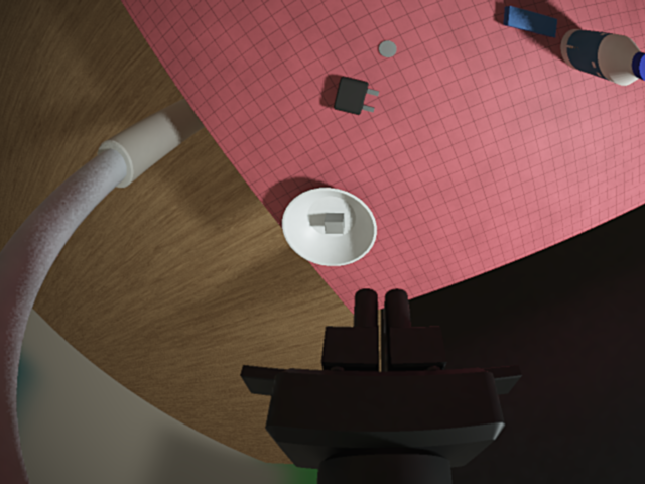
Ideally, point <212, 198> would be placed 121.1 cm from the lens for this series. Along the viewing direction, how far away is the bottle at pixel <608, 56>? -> The range from the camera to the bottle at pixel <608, 56> is 18.2 cm.
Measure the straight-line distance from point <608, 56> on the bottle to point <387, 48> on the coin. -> Going straight from point <608, 56> on the bottle to point <387, 48> on the coin covers 25.6 cm.
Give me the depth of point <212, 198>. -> Measured from the camera, point <212, 198> is 139.2 cm away.
